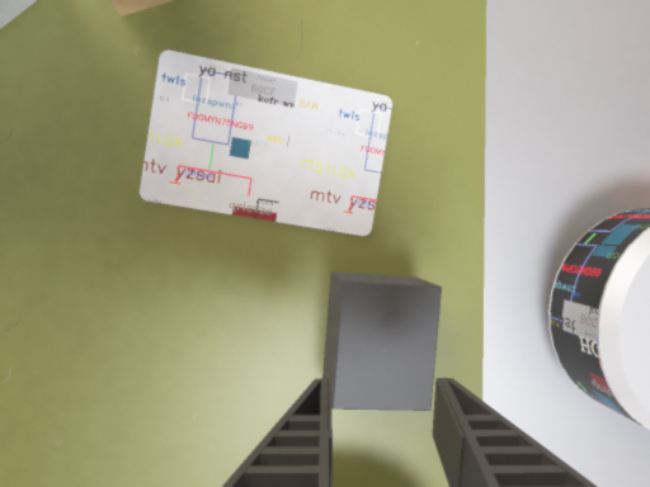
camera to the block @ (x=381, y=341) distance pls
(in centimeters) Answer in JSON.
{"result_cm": 14.6}

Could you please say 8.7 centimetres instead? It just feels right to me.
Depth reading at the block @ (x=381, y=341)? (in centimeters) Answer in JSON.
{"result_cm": 14.6}

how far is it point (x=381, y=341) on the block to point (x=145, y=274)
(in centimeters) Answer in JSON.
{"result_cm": 8.8}

